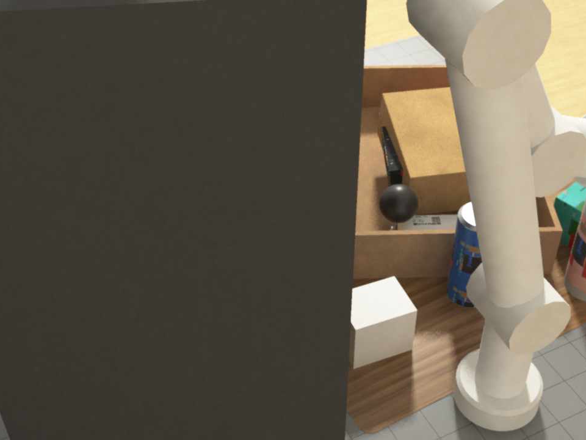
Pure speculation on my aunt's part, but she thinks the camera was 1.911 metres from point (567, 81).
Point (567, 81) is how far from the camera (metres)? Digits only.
2.645
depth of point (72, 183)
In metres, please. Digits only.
0.609
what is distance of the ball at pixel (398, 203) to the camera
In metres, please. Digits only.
1.101
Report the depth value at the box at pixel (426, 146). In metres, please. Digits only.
1.161
